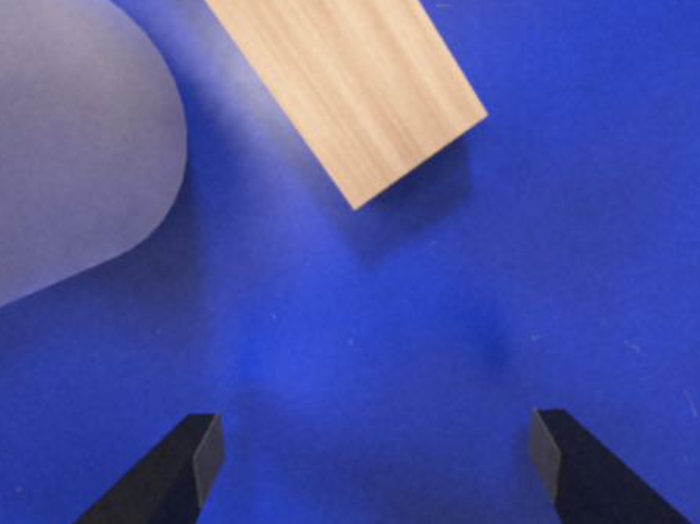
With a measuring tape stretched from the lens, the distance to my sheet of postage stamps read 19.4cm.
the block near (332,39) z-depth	10.7cm.
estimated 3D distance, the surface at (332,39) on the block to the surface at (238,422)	11cm.
